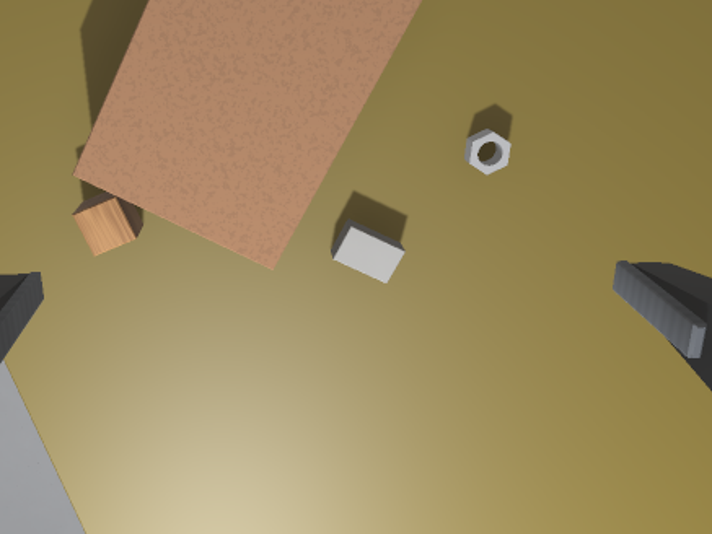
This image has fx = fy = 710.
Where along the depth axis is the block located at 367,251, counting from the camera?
Approx. 50.5cm
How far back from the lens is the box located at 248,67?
Approx. 40.3cm
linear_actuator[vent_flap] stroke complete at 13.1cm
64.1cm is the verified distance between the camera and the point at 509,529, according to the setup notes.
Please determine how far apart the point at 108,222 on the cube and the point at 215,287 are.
Approx. 10cm
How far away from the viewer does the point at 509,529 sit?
64.1cm
